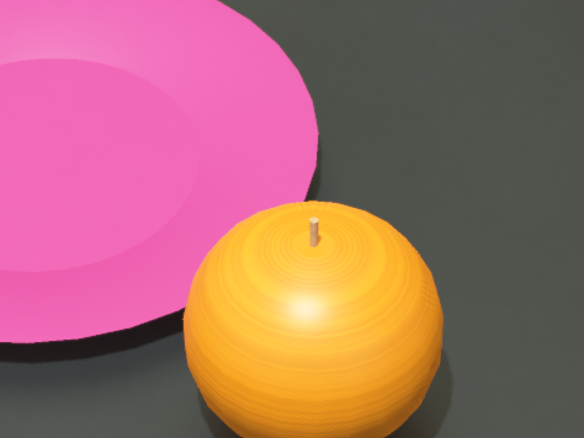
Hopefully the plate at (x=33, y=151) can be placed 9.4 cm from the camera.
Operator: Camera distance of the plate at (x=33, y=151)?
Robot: 86.4 cm.
